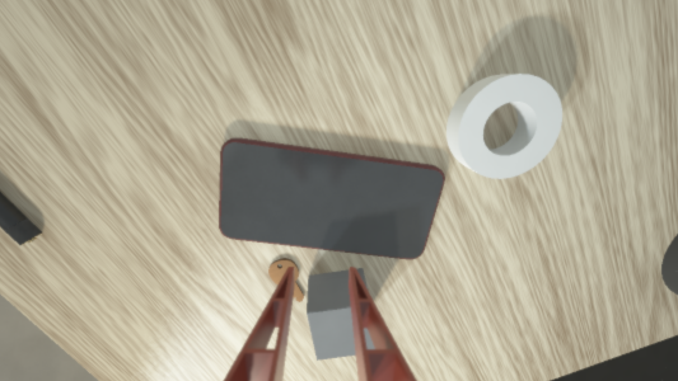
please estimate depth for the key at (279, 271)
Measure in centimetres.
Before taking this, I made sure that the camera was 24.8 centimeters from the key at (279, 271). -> 24.8 centimeters, going by the figure you gave.
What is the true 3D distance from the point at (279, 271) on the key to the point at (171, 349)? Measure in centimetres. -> It comes to 13.3 centimeters.
